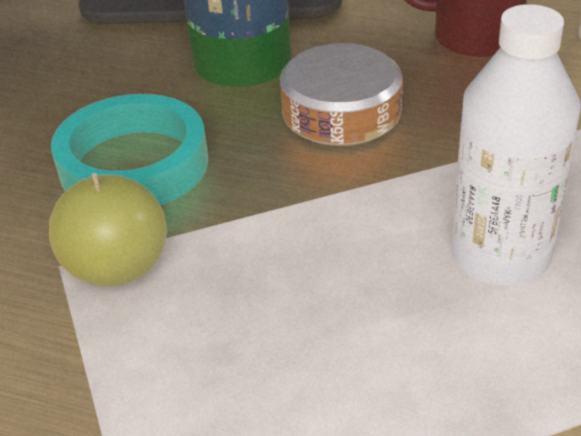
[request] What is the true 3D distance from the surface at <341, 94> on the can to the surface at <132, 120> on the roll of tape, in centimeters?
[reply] 14.9 cm.
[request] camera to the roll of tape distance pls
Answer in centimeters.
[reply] 64.2 cm.
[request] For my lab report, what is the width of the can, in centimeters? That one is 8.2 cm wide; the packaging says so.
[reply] 8.2 cm.
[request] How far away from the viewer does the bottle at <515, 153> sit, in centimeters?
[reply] 47.1 cm.
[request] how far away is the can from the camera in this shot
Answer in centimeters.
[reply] 62.2 cm.
